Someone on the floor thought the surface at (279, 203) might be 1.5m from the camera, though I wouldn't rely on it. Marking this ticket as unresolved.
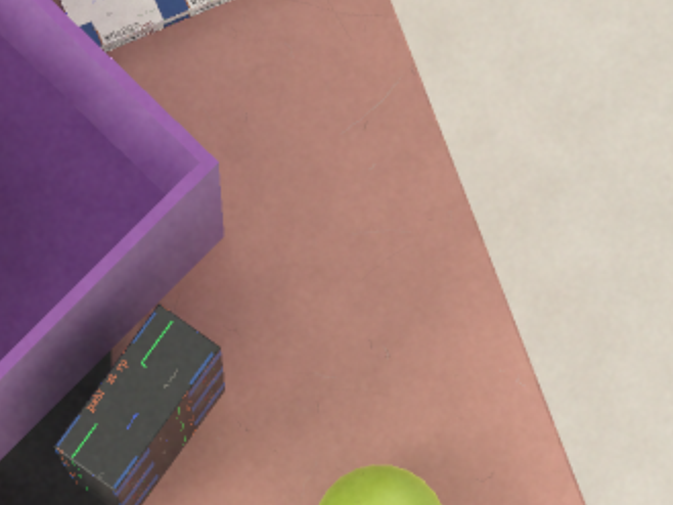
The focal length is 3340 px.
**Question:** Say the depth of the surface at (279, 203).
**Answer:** 1.9m

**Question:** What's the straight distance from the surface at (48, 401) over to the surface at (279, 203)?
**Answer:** 0.18m

